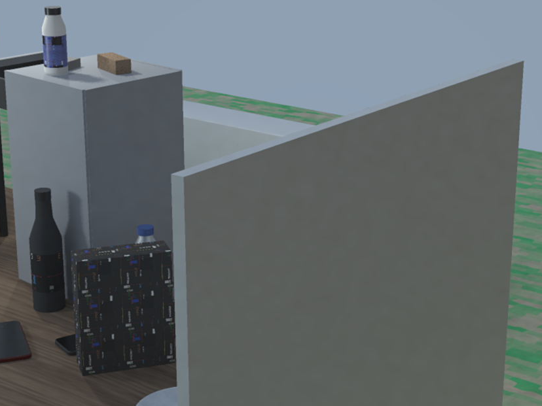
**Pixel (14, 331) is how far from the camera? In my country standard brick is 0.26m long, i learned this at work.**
Around 2.23m.

